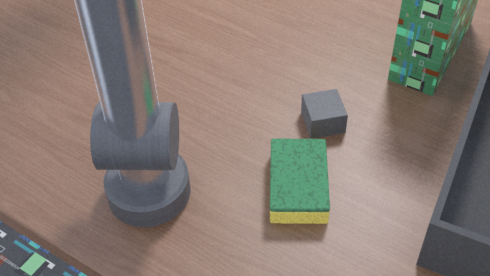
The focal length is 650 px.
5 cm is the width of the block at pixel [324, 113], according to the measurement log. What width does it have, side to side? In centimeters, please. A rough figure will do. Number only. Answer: 5
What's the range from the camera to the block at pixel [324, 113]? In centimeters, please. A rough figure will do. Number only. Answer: 74
